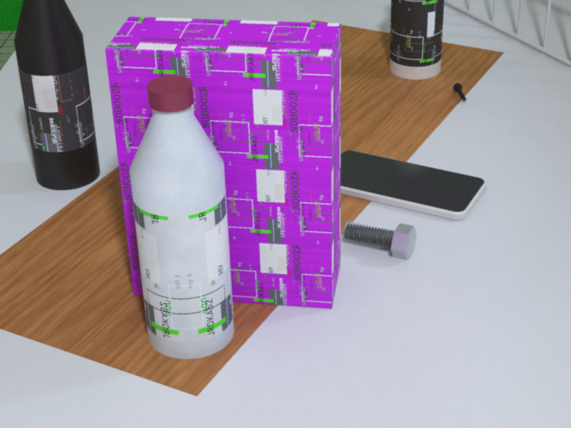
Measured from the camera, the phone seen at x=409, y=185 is 1 meter away.
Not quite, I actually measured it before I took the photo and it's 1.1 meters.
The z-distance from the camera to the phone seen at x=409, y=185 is 1.1 meters.
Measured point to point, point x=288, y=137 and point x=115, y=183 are 0.33 meters apart.
